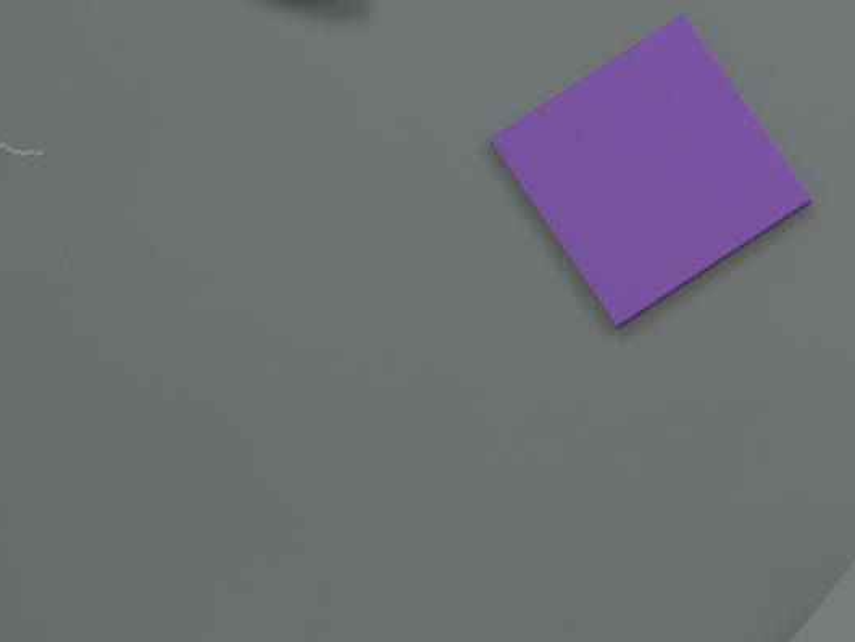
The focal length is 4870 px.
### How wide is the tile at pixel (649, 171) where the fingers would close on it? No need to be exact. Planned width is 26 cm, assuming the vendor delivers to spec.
About 5 cm

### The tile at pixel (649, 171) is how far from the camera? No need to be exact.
About 101 cm

